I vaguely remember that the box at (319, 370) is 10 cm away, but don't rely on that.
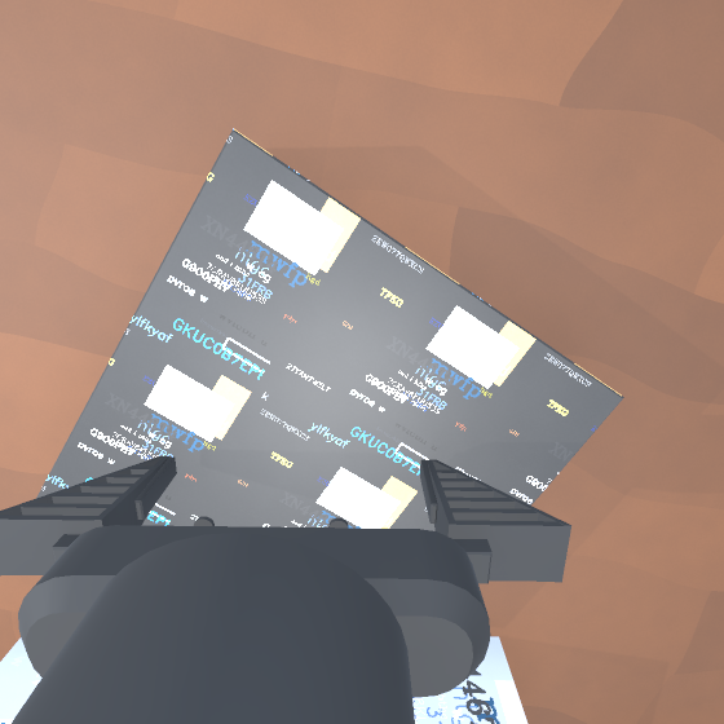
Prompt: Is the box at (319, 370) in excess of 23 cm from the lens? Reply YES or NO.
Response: NO.

